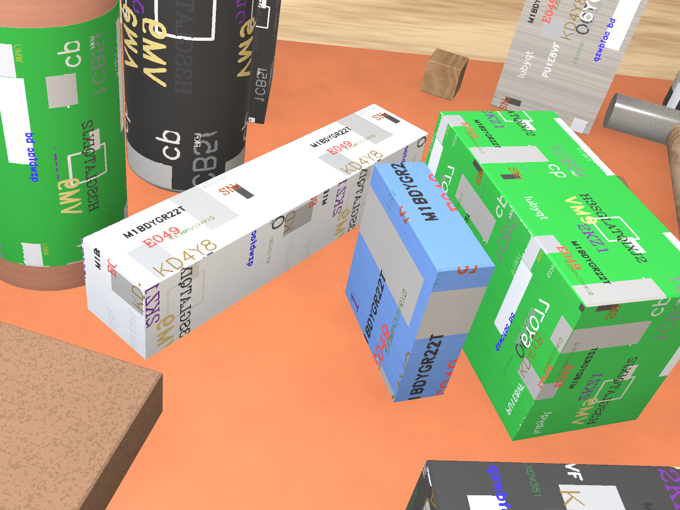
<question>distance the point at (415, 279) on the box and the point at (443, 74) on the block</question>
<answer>28.9 cm</answer>
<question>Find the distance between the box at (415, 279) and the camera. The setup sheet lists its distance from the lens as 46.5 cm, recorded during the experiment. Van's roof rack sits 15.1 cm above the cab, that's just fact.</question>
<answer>46.5 cm</answer>
